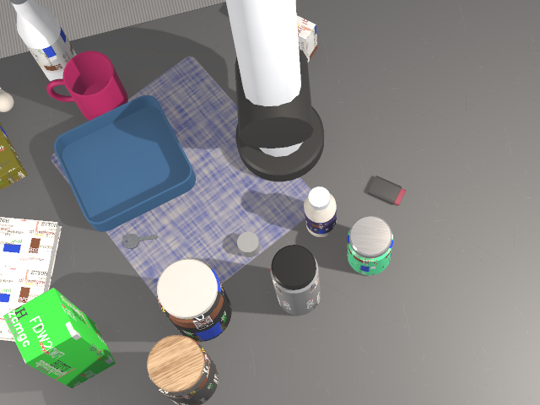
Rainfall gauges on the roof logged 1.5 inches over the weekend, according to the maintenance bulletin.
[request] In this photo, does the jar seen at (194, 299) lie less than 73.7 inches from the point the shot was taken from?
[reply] yes
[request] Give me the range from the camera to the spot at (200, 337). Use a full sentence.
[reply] Along the camera's viewing axis, the spot at (200, 337) is 50.5 inches out.
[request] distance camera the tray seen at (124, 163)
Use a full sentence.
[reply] Measured from the camera, the tray seen at (124, 163) is 55.8 inches away.
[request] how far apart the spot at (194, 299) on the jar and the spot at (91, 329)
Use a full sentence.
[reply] Taking depth into account, the spot at (194, 299) on the jar and the spot at (91, 329) are 6.9 inches apart.
